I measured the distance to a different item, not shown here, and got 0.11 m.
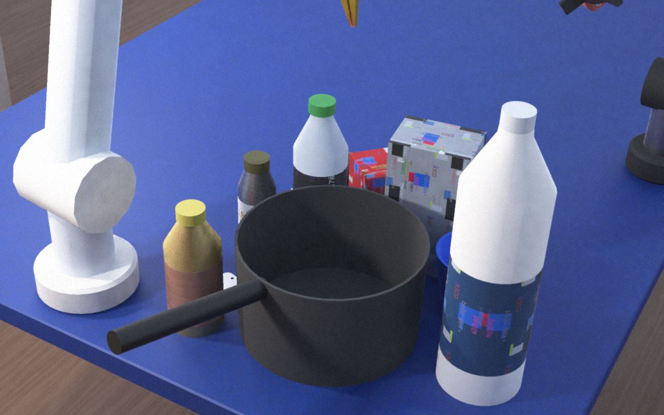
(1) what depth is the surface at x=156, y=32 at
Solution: 1.698 m.
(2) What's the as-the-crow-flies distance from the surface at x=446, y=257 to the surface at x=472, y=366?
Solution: 0.172 m.
